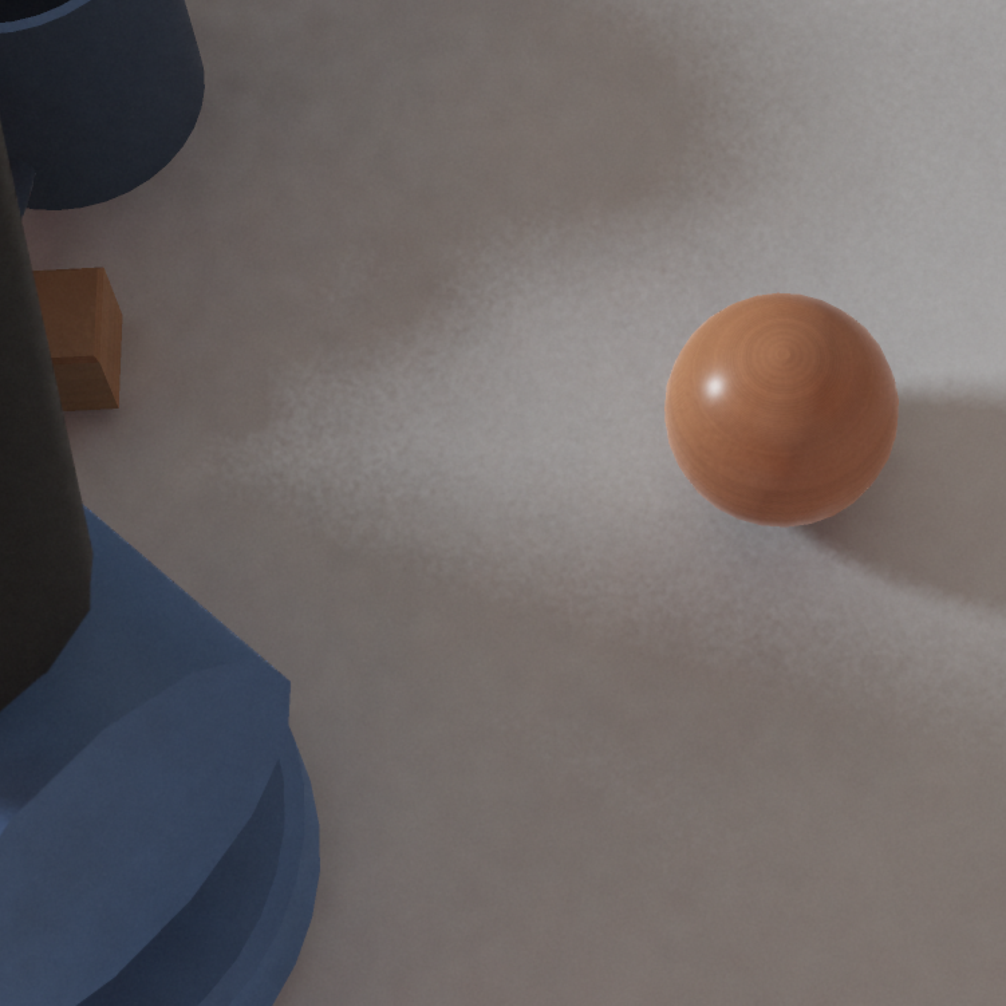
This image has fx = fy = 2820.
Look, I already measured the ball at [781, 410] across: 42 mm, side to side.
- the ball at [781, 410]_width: 42 mm.
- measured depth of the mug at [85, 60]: 522 mm.
